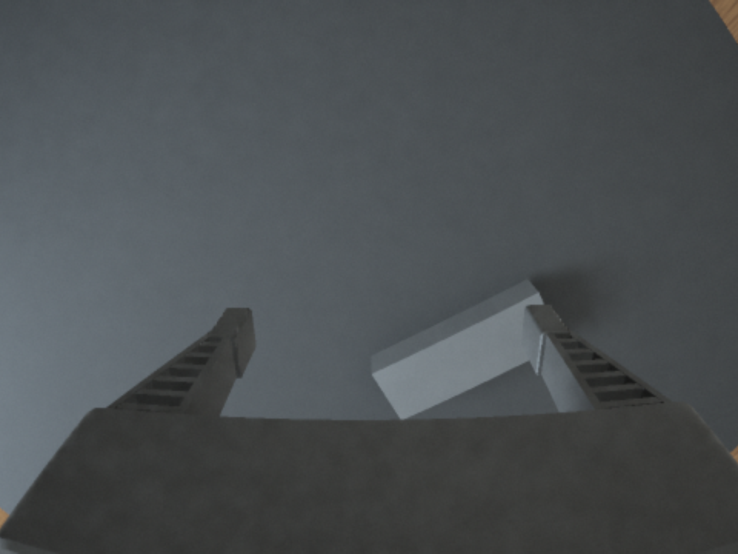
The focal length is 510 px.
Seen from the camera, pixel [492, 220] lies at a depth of 28.9 cm.
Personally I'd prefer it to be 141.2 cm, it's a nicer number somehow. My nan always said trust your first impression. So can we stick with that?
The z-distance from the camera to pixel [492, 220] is 28.9 cm.
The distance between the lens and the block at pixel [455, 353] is 29.4 cm.
